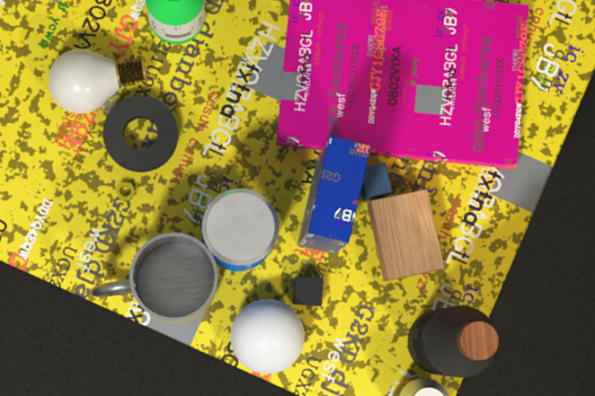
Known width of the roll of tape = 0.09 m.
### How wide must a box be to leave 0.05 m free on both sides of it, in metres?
It works out to 0.19 m.

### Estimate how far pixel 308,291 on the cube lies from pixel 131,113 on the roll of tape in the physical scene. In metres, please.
Straight-line distance, pixel 131,113 on the roll of tape to pixel 308,291 on the cube: 0.3 m.

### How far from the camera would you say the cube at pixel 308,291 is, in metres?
The camera sees the cube at pixel 308,291 at a depth of 2.06 m.

